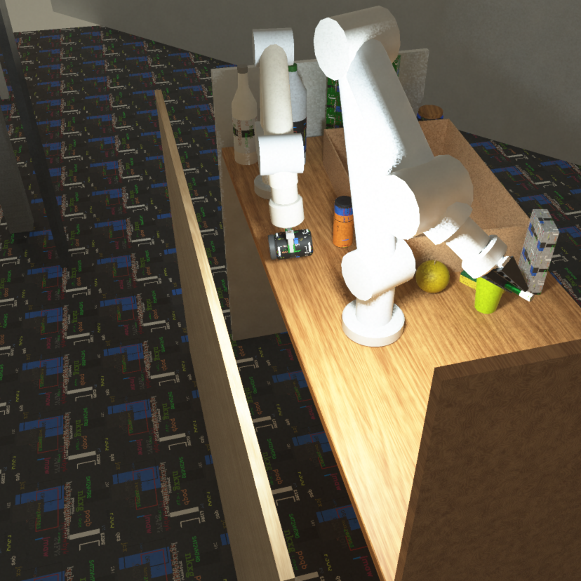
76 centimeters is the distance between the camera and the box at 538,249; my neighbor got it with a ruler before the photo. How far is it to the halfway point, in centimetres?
It works out to 38 centimeters.
